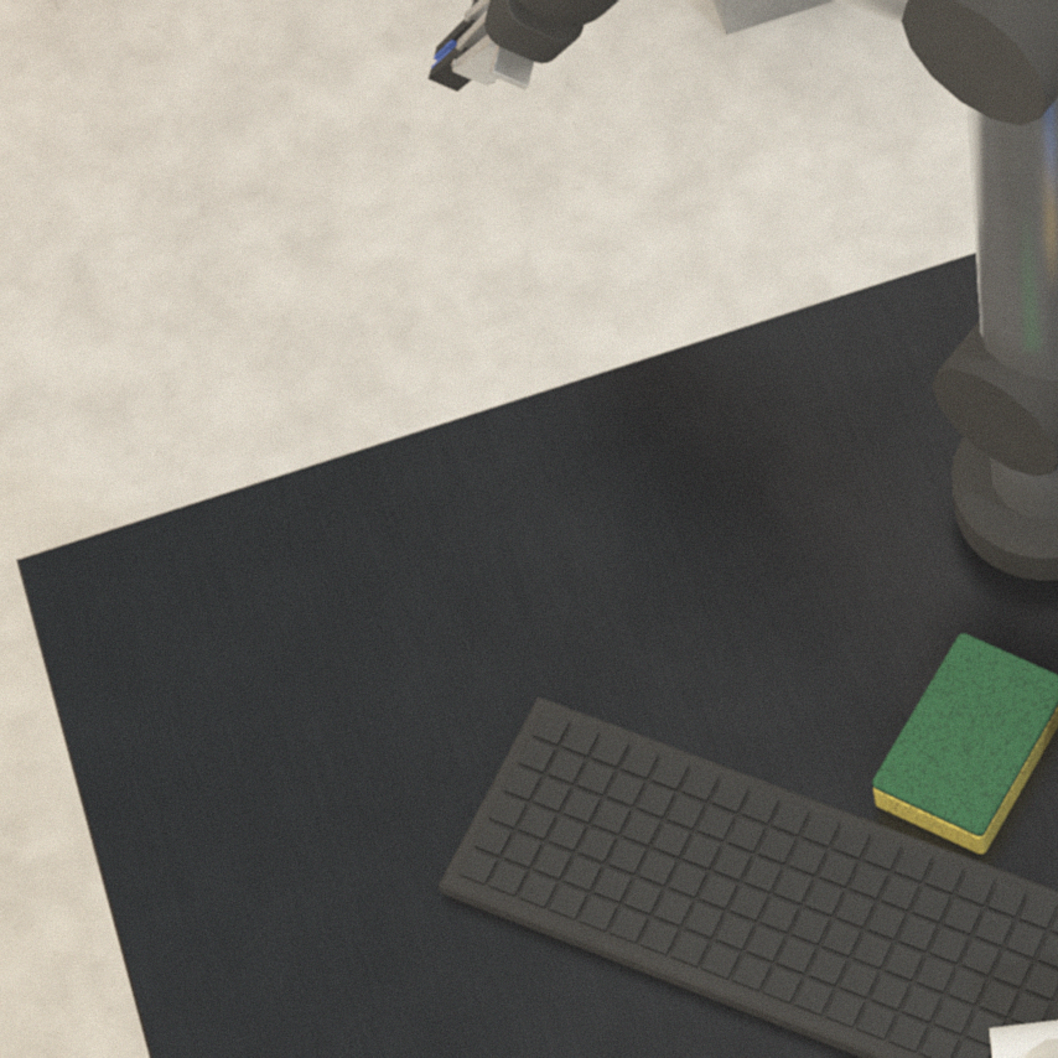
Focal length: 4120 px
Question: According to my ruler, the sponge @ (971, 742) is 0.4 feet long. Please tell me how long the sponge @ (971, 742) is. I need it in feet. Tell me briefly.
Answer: 0.4 feet.

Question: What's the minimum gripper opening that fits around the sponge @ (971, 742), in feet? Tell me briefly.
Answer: 0.3 feet

